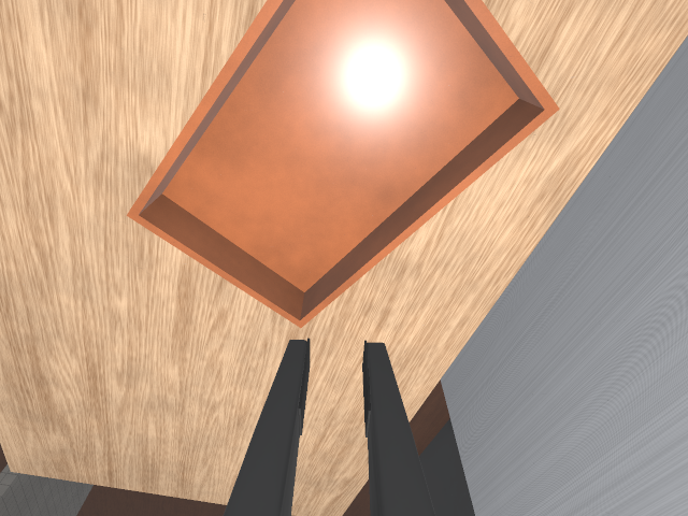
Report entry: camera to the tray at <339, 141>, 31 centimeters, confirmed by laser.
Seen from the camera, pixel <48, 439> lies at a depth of 57 centimeters.
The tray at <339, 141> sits 31 centimeters from the camera.
